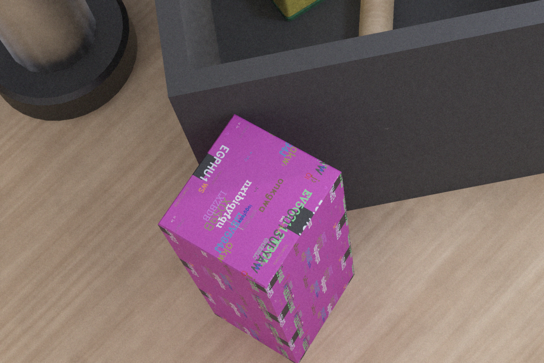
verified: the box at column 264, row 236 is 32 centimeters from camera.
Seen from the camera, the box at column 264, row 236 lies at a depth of 32 centimeters.
